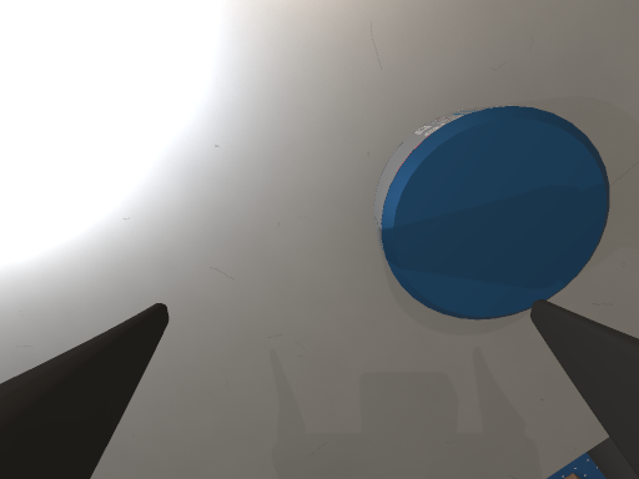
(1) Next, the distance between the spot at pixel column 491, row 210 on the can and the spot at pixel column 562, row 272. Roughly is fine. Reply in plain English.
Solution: The distance is about 4 centimetres.
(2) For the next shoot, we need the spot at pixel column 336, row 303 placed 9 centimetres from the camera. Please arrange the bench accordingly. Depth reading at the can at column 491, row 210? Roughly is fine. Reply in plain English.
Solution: I'd estimate 13 centimetres.
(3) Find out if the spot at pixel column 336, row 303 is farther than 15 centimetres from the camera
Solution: yes
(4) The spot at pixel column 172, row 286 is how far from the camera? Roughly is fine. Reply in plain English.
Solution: Approximately 18 centimetres.
